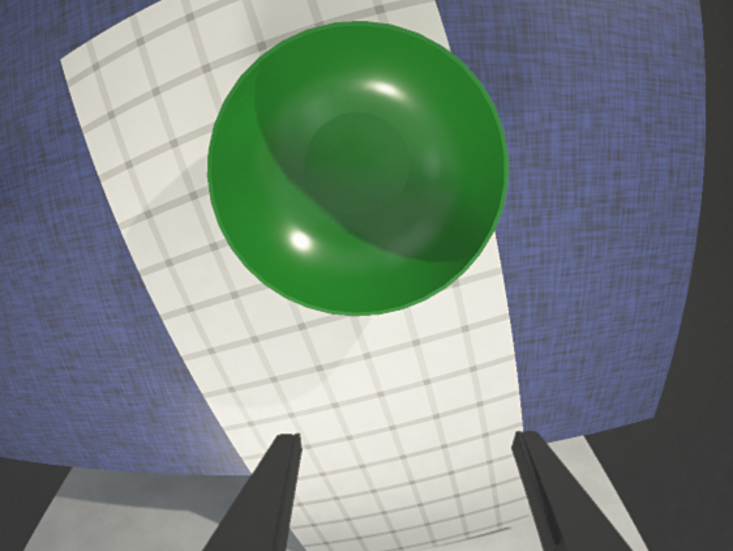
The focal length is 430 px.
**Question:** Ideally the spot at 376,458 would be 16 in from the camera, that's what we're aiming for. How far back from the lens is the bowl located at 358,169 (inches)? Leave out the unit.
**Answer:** 12.7

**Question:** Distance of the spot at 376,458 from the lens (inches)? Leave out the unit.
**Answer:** 17.3

